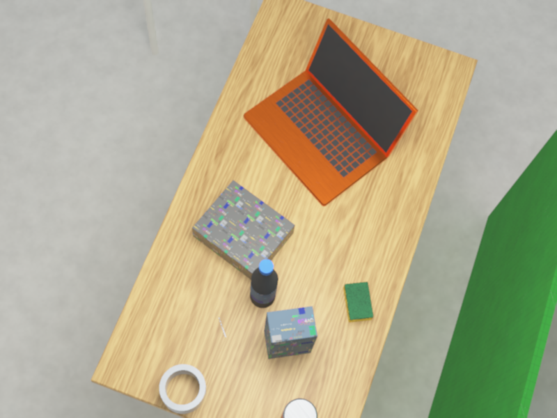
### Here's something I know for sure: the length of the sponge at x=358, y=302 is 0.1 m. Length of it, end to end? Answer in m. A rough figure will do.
0.1 m.

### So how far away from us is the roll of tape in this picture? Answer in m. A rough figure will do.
Approx. 2.1 m.

